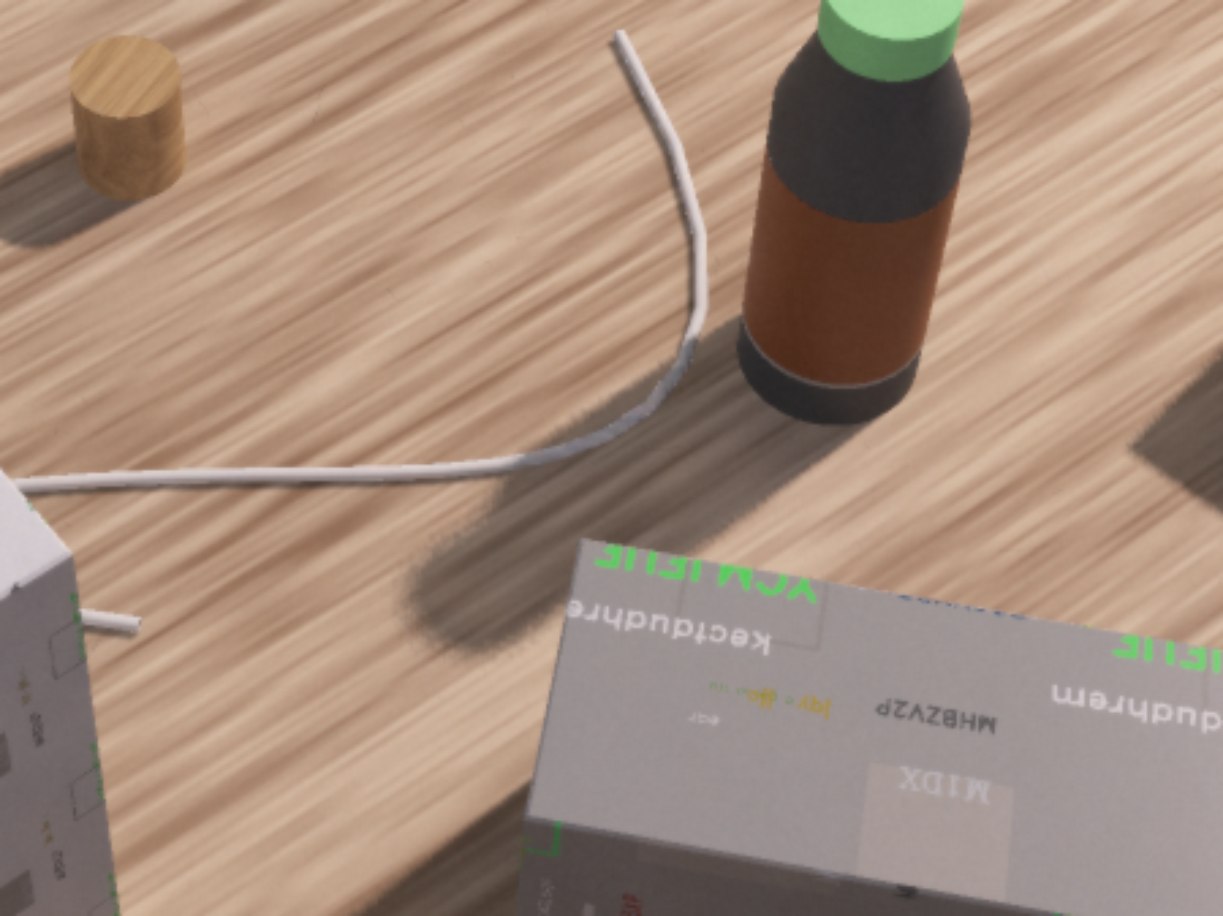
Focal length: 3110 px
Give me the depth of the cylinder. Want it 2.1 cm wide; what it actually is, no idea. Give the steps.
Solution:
True size ≈ 2.6 cm
Edge pixels: (74, 121), (180, 114)
Size in pixels = √((180 − 74)² + (121 − 114)²) = 106 px
Distance = focal length × true size / size in pixels = 3110 × 2.6 / 106 = 76.3 cm
